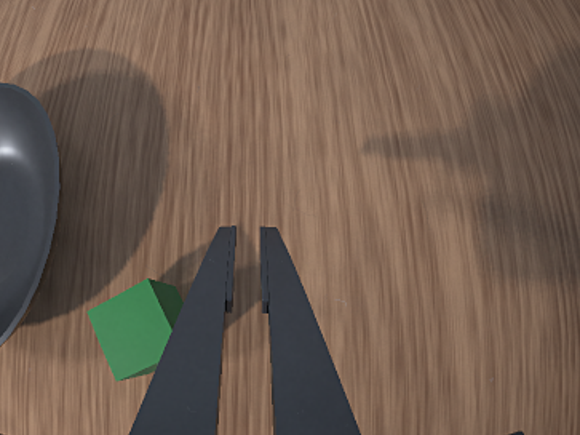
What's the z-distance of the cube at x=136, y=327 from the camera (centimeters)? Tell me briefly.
The camera is separated from the cube at x=136, y=327 by 14.5 centimetres.
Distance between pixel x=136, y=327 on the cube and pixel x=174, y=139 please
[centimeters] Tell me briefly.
The direct distance between pixel x=136, y=327 on the cube and pixel x=174, y=139 works out to 10.4 centimetres.
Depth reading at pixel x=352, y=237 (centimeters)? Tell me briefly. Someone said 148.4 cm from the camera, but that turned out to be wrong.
Measured from the camera, pixel x=352, y=237 is 18.2 centimetres away.
